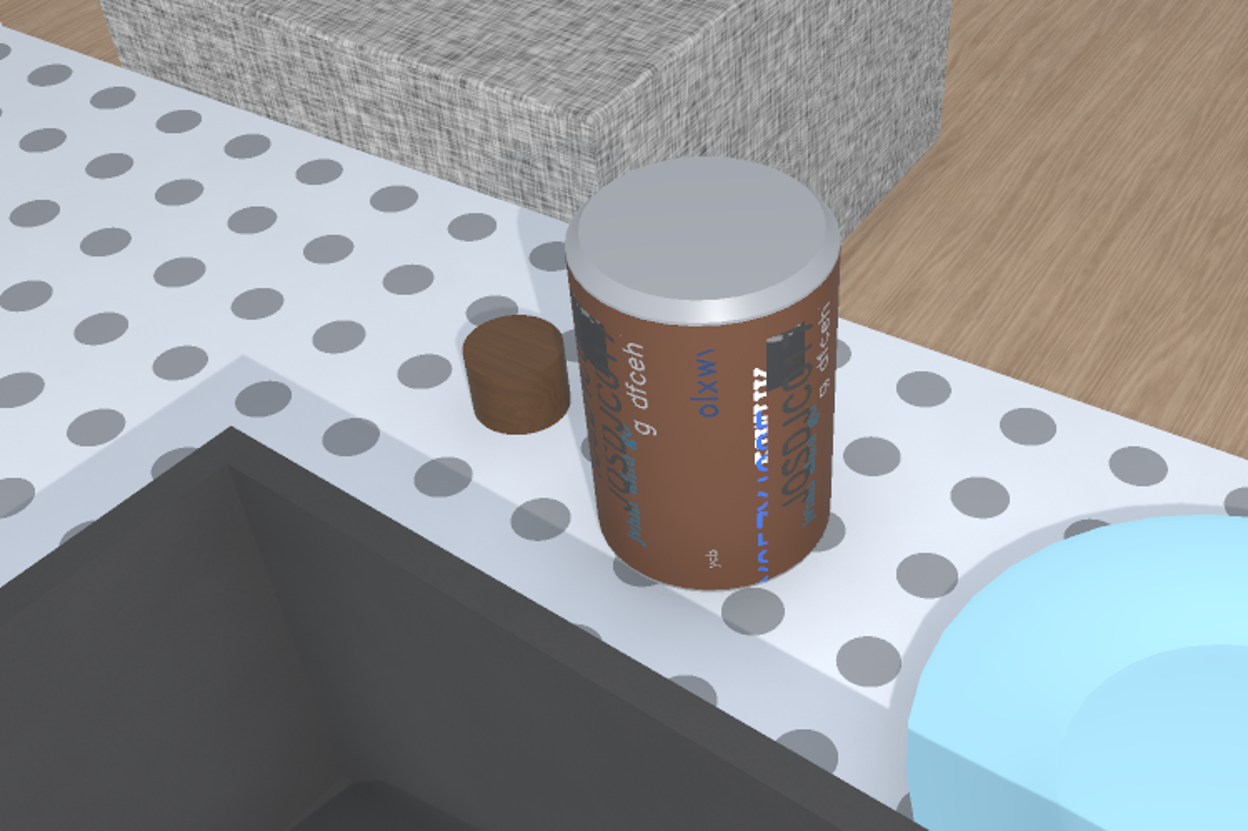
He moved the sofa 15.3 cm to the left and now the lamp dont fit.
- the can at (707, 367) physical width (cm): 7
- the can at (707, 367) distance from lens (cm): 38.5
